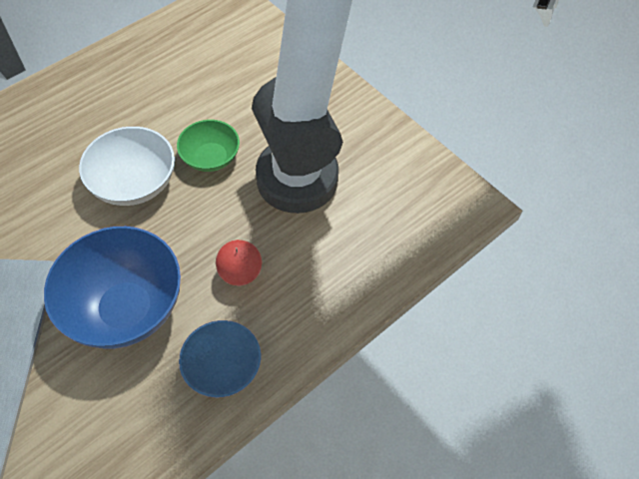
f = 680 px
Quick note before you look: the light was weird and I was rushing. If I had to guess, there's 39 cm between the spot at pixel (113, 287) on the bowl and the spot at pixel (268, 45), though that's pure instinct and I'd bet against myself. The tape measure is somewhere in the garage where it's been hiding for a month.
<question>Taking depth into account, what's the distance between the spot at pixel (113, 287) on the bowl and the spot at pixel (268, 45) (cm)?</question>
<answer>52.8 cm</answer>
